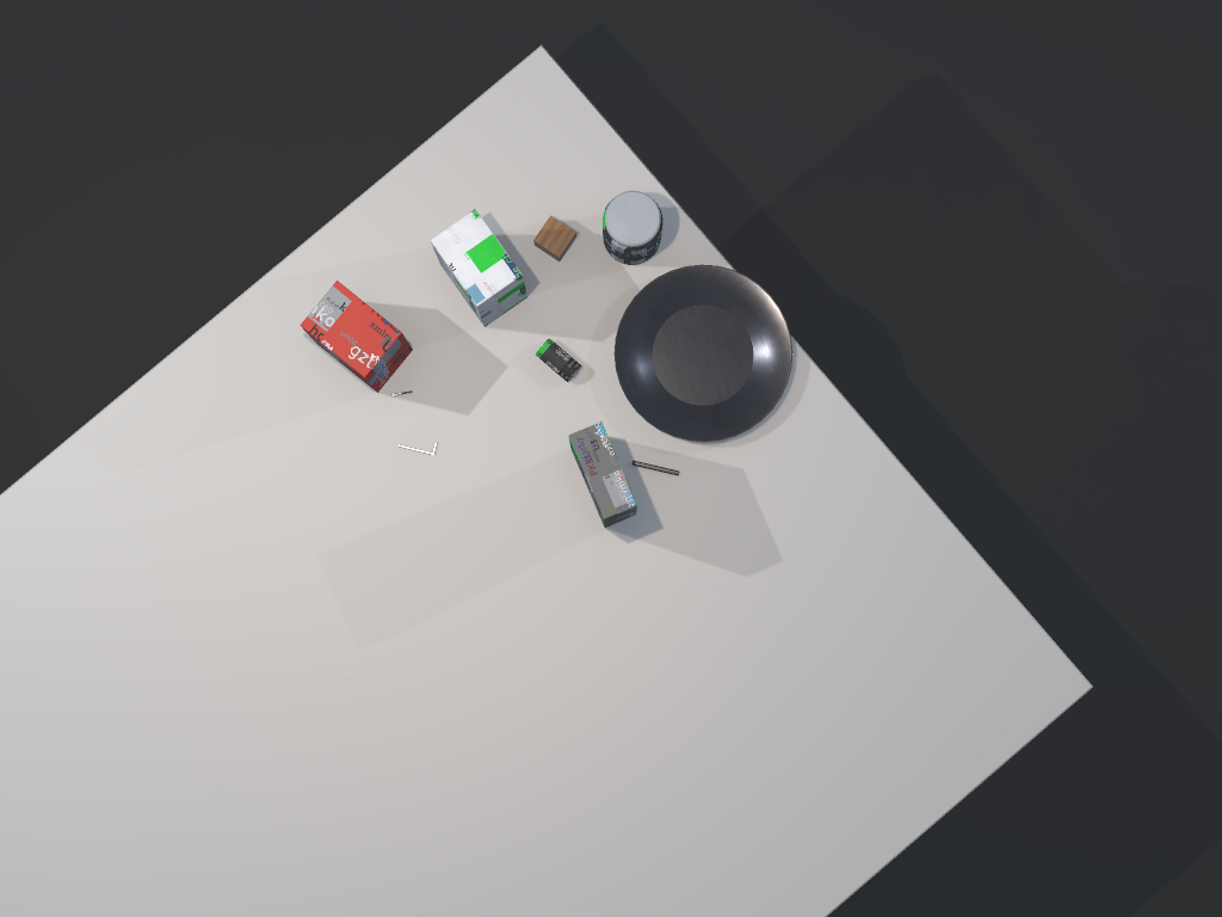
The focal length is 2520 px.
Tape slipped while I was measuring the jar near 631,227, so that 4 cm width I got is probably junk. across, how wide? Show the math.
Depth ≈ 286.6 cm
Edges: (603, 228), (661, 228)
Size in the image = 661 - 603 = 58 px
Real size = depth × size in the image / focal length = 286.6 × 58 / 2520 = 6.6 cm
